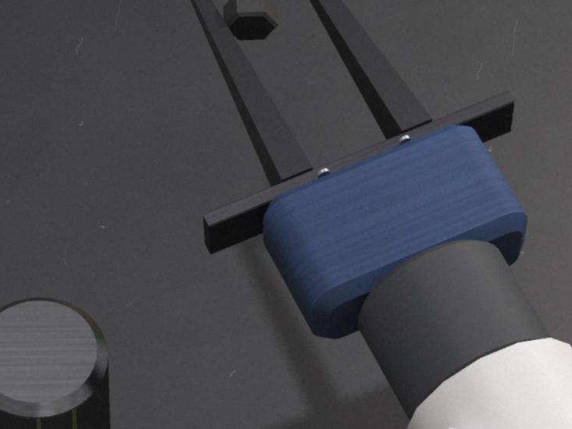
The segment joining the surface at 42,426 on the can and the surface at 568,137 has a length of 34.6 centimetres.
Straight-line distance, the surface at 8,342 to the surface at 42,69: 26.7 centimetres.
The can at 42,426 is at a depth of 97.5 centimetres.
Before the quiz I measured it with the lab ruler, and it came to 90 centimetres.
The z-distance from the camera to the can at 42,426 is 90 centimetres.
